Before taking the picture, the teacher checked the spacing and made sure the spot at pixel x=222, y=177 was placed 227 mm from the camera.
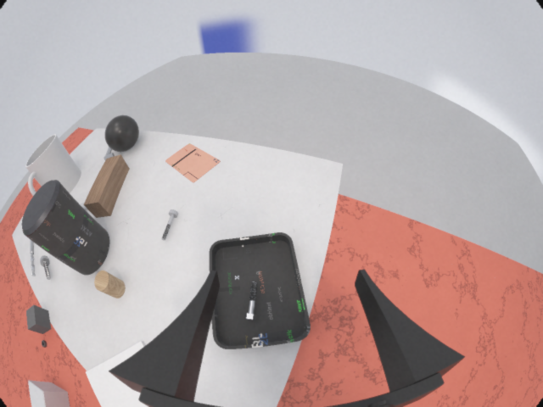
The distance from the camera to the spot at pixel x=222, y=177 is 227 mm.
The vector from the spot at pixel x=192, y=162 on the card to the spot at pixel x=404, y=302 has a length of 274 mm.
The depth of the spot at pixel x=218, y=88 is 2018 mm.
